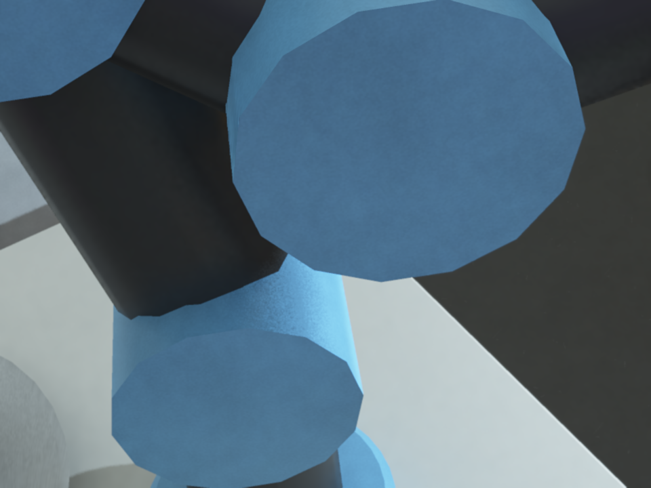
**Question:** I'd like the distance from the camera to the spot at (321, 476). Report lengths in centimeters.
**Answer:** 40 centimeters

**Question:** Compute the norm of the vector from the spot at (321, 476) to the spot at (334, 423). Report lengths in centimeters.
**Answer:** 6.3 centimeters

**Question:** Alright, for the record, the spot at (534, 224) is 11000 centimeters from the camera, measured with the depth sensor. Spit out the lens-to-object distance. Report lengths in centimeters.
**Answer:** About 183.1 centimeters, going by the photo. Is 11000 centimeters a typo?

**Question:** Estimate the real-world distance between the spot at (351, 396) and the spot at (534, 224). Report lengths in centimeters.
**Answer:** 153.3 centimeters

